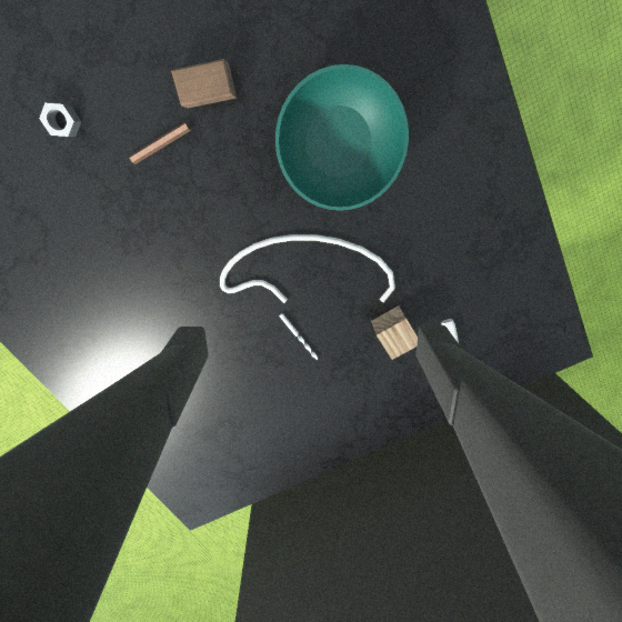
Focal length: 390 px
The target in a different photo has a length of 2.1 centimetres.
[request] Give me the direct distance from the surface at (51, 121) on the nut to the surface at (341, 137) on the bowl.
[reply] 26.2 centimetres
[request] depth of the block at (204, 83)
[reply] 32.2 centimetres
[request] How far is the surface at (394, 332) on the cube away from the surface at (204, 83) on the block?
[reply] 28.9 centimetres
